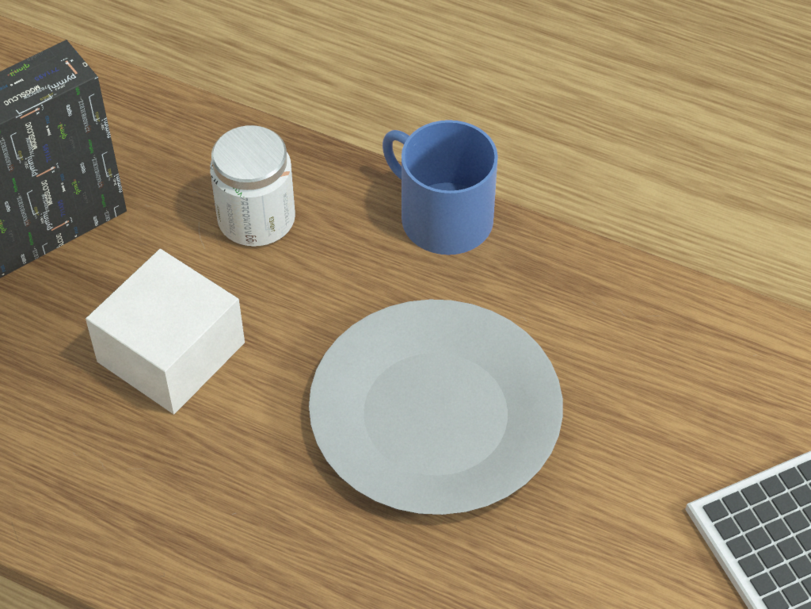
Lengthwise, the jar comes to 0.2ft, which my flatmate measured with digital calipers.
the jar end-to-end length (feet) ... 0.2
